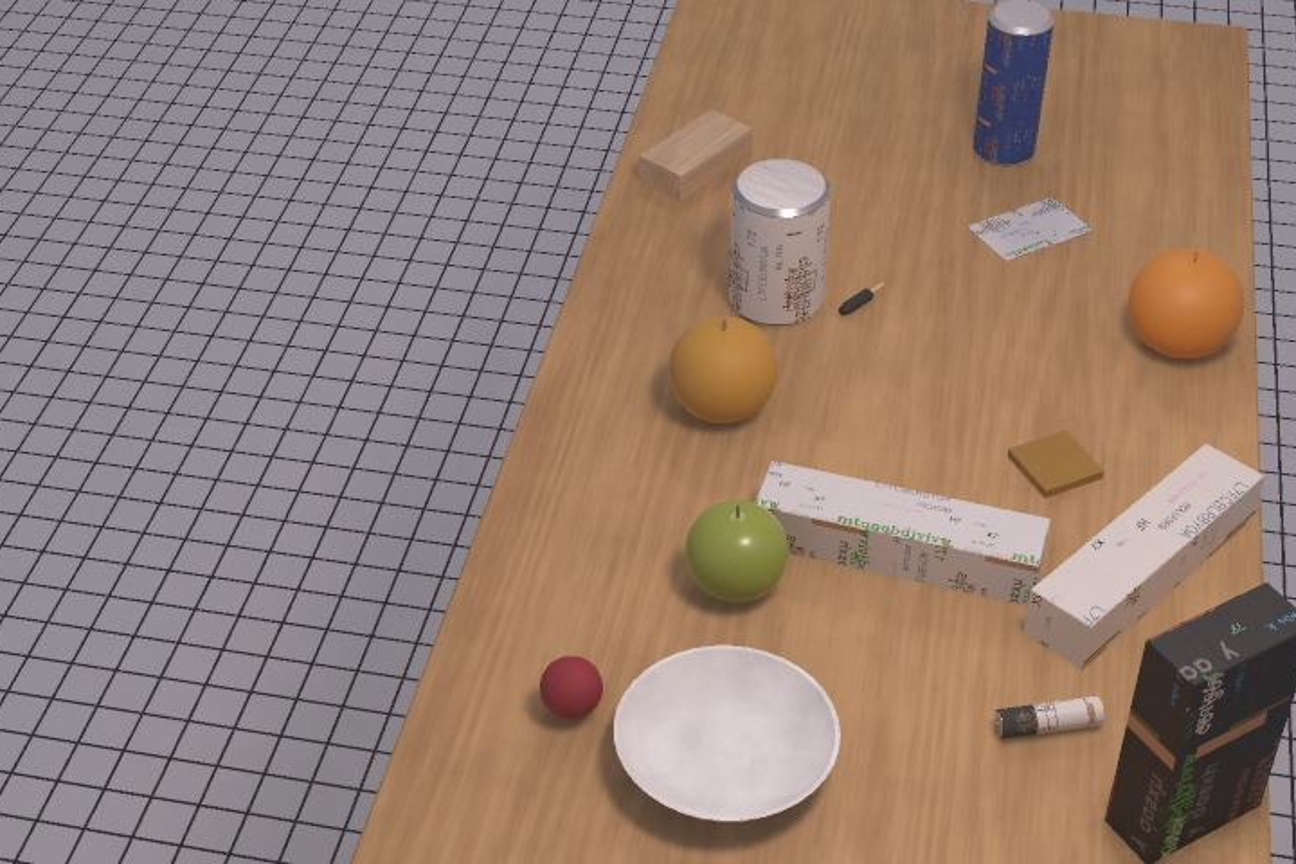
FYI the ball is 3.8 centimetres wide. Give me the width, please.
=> 3.8 centimetres
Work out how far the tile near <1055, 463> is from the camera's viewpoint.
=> 144.9 centimetres
